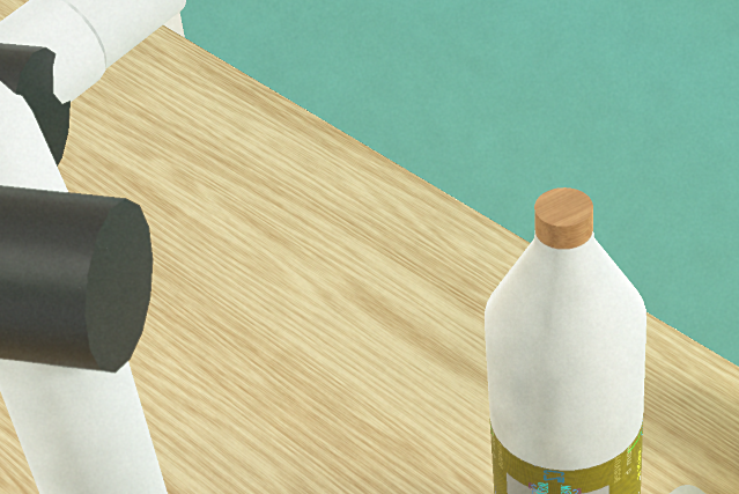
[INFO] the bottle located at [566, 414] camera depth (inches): 37.1
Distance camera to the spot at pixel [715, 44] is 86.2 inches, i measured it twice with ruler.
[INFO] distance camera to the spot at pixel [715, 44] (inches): 86.2
